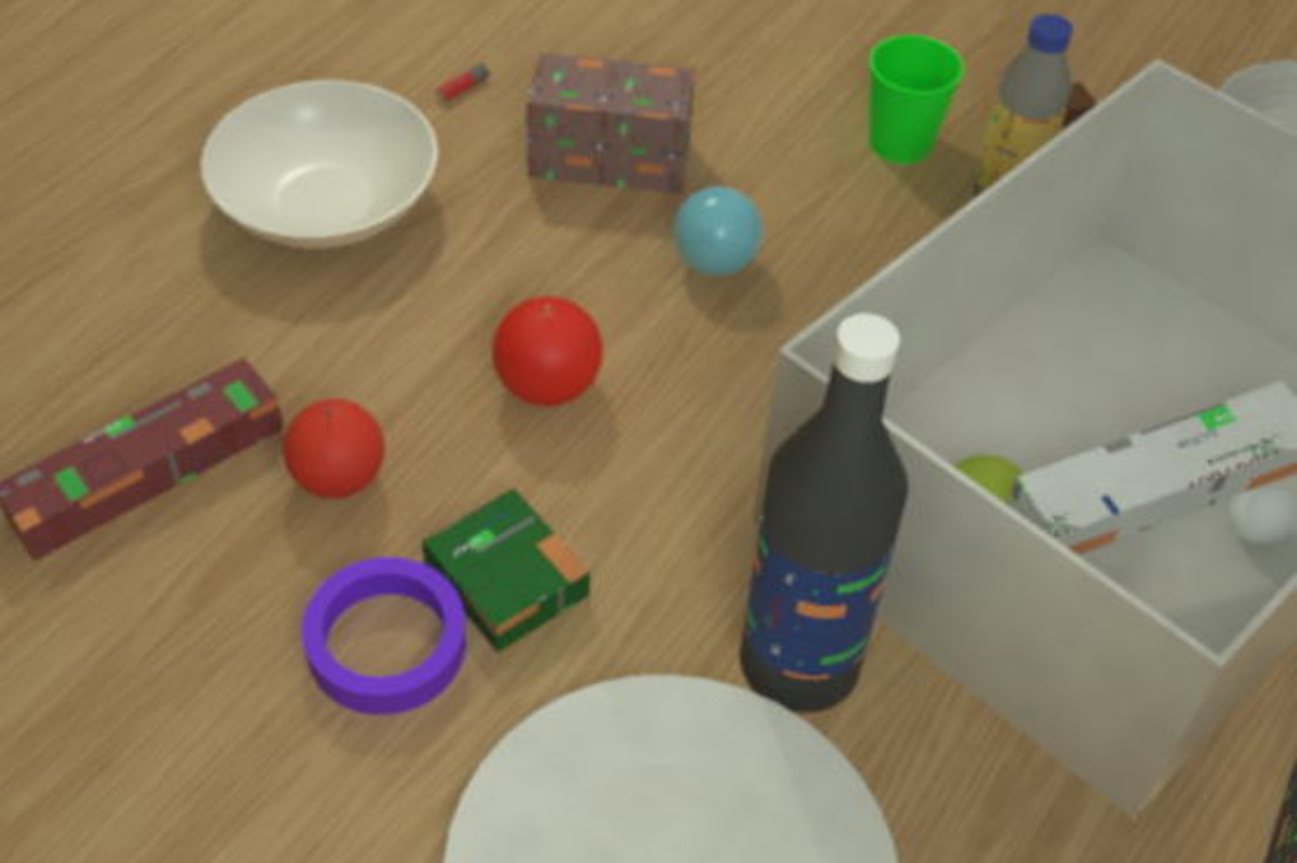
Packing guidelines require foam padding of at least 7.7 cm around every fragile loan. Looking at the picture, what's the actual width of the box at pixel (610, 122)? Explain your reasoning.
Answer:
Depth: about 128.6 cm
Endpoints: (528, 115), (689, 131)
Size in pixels = sqrt((689 - 528)^2 + (131 - 115)^2) = 162 px
Focal length: about 1670 px
Actual size = depth * size in pixels / focal length = 128.6 * 162 / 1670 = 12.5 cm
